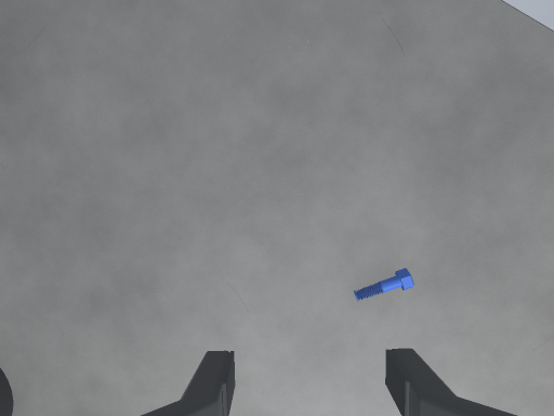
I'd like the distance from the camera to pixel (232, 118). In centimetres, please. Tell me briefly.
The distance between the lens and pixel (232, 118) is 22 cm.
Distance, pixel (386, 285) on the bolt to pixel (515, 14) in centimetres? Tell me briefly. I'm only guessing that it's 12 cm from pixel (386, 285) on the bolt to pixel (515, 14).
Pixel (386, 285) on the bolt and pixel (515, 14) are 19 cm apart.
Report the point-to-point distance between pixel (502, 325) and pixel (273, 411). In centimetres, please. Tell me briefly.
Pixel (502, 325) and pixel (273, 411) are 17 cm apart.
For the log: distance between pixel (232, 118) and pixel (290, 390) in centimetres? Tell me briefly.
Measured point to point, pixel (232, 118) and pixel (290, 390) are 20 cm apart.
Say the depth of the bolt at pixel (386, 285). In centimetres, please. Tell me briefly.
The depth of the bolt at pixel (386, 285) is 22 cm.
